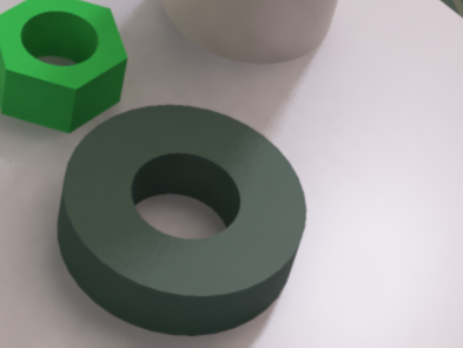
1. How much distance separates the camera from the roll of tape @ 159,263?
41.7 centimetres
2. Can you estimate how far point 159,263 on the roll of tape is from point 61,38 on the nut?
10.1 centimetres
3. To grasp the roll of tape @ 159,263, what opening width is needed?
6.9 centimetres
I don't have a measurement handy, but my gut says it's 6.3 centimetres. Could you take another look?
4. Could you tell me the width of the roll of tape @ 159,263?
6.9 centimetres
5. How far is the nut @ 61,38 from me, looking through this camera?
48.8 centimetres
